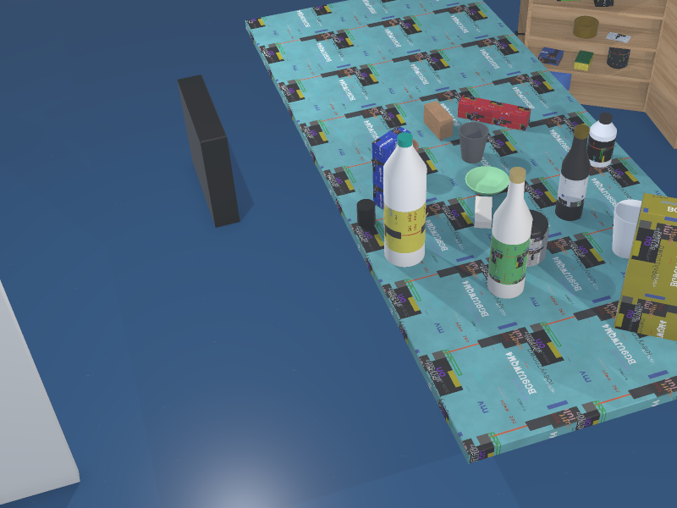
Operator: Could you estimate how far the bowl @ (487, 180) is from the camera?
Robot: ~219 cm
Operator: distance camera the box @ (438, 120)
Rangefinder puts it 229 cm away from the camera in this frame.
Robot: 229 cm
